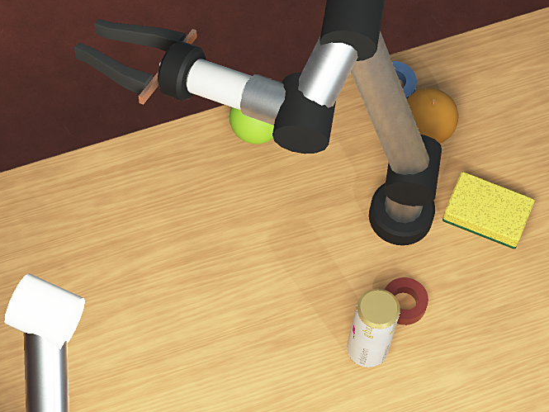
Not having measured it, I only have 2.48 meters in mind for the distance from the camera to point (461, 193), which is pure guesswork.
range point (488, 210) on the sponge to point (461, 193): 0.04 meters.
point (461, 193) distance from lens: 2.72 meters.
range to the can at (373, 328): 2.52 meters.
